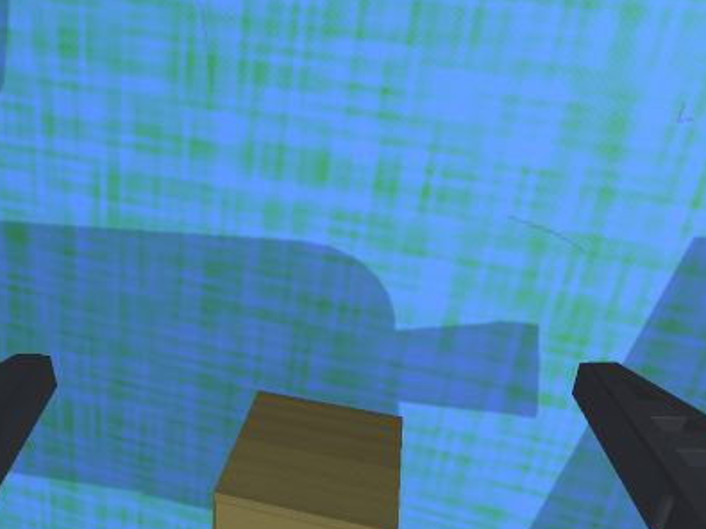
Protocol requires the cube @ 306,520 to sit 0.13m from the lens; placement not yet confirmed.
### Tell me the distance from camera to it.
About 0.104m from the camera.

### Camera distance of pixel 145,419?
Looks like 0.143m.

